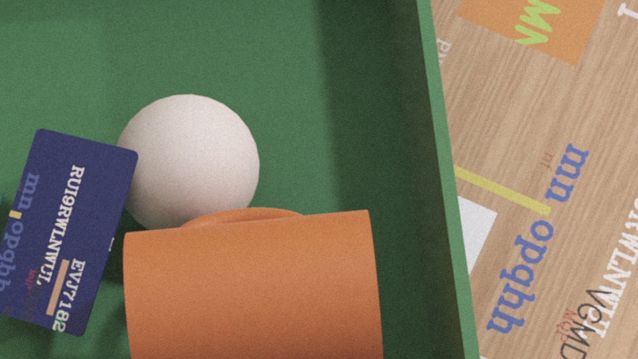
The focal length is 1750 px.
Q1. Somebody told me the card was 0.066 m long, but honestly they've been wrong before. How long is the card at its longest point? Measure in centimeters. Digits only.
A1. 8.6

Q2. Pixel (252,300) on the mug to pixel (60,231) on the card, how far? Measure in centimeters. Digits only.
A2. 12.8

